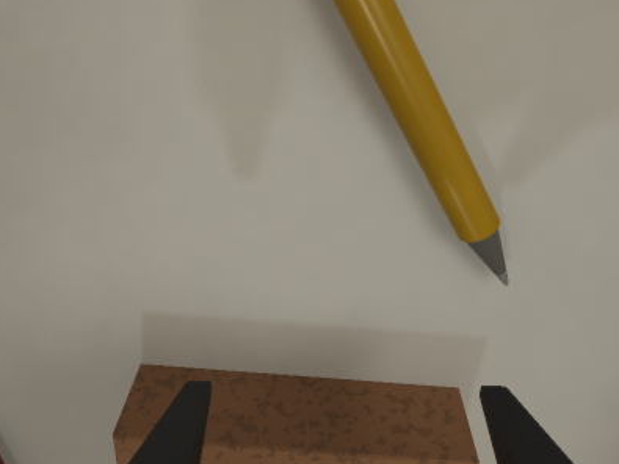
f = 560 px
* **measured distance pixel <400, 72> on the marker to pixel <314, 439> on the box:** 124 mm
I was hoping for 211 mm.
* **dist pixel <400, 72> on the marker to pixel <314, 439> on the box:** 124 mm
